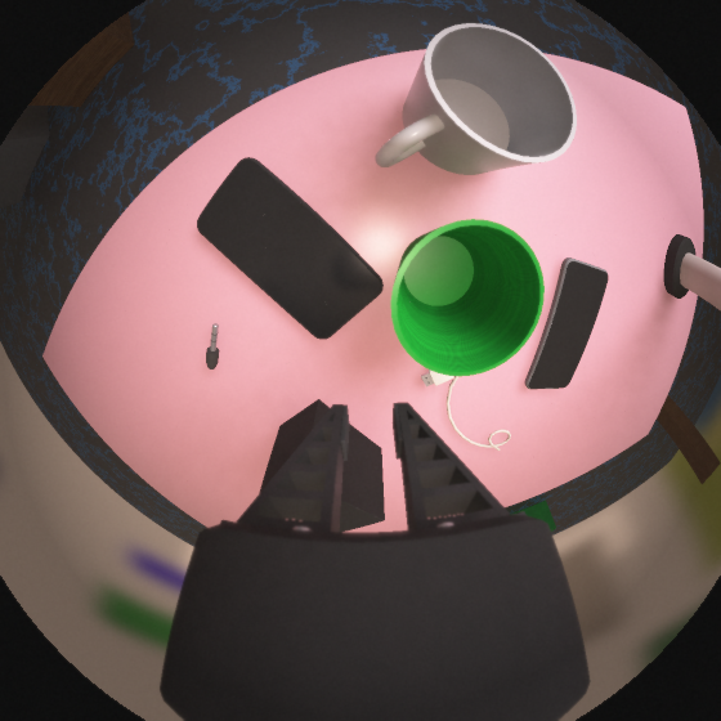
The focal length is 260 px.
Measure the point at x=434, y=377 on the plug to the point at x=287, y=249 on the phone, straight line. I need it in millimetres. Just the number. 169
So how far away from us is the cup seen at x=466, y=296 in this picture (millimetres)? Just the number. 194
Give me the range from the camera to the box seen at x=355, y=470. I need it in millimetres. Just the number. 241
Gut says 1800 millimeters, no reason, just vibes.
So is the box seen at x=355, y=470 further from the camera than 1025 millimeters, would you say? No.
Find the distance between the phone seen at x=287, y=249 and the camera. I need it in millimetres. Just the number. 177
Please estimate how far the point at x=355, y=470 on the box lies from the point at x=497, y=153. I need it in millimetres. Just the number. 267
